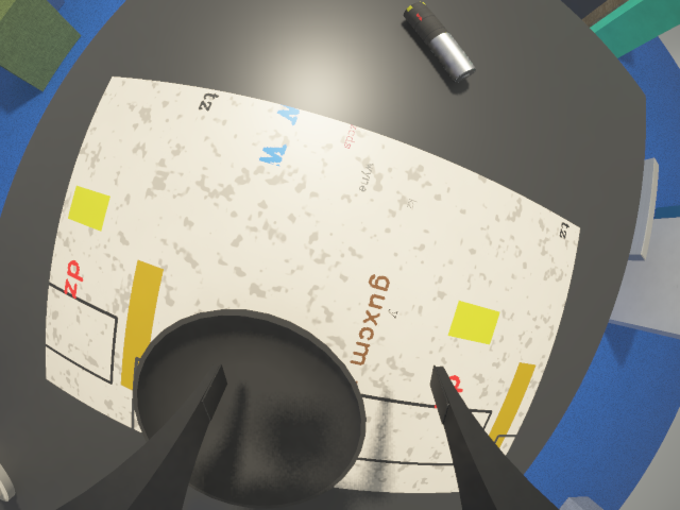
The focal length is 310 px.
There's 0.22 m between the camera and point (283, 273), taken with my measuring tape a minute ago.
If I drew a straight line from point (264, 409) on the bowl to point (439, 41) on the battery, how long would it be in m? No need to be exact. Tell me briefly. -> 0.34 m
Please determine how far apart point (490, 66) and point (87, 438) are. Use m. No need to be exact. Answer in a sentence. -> I get 0.56 m.
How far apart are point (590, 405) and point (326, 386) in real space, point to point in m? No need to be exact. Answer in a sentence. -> It comes to 2.58 m.
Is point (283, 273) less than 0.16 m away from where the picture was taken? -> Nope.
